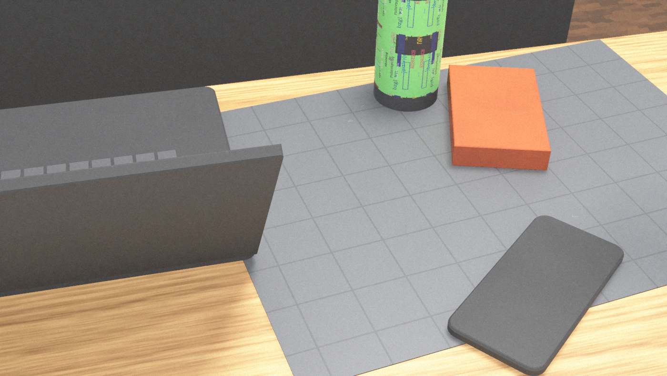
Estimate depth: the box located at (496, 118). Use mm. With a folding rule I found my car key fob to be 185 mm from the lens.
844 mm

